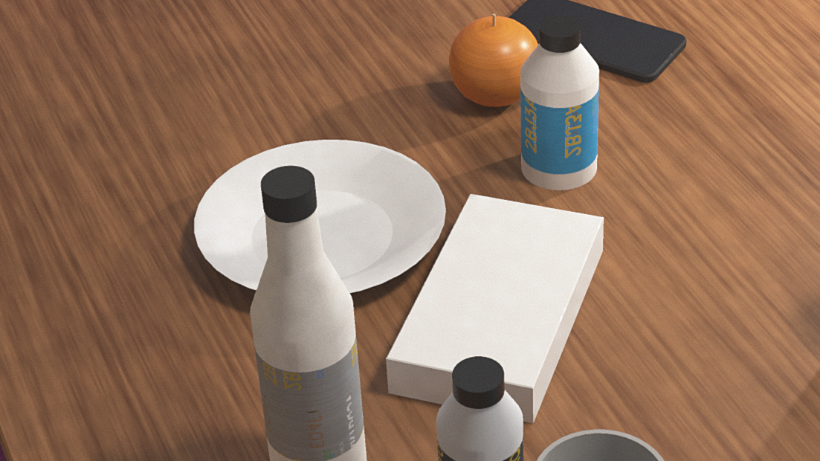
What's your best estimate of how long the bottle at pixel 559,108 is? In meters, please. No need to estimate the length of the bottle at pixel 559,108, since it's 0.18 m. 0.18 m
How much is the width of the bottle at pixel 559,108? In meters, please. 0.08 m
